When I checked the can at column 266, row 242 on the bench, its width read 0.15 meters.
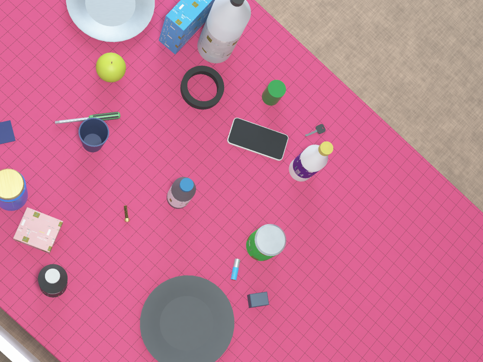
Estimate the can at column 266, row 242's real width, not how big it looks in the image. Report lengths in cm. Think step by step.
Real span ≈ 15.0 cm (your figure)
So the width is 15.0 cm.
